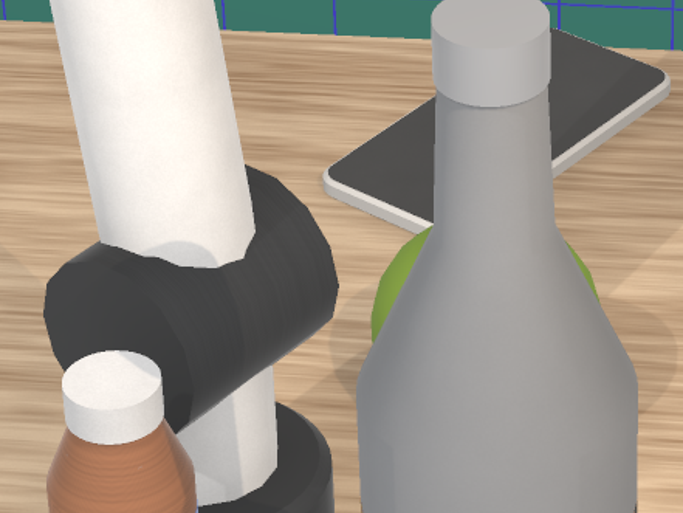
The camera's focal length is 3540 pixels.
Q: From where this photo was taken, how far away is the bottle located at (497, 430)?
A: 92 cm, roughly.
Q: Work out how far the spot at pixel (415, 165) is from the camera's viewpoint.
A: Its depth is about 137.1 cm.
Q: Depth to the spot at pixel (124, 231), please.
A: About 110.8 cm.
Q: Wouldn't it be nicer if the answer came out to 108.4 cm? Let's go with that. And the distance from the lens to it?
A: Around 110.8 cm.
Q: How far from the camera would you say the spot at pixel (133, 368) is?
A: That's 107.7 cm.
